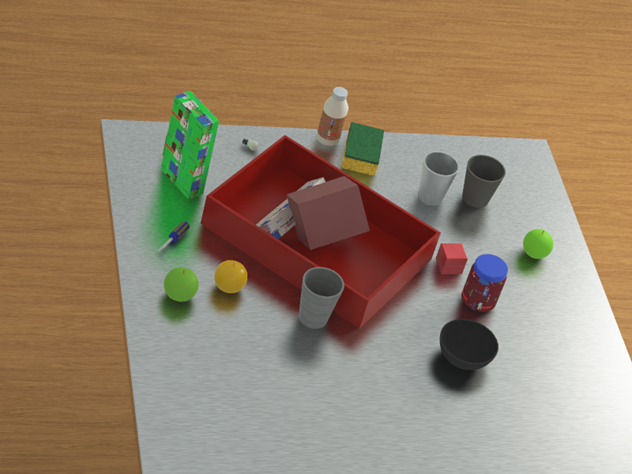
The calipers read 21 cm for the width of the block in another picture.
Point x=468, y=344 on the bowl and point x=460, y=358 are 4 cm apart.
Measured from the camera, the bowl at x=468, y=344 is 321 cm away.
